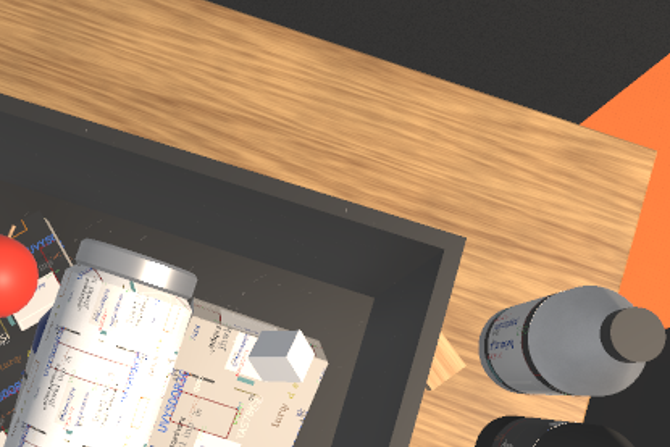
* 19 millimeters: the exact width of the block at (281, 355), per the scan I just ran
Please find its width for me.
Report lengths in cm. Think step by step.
True size ≈ 1.9 cm (as stated)
No estimate is needed, so the answer is 1.9 cm.
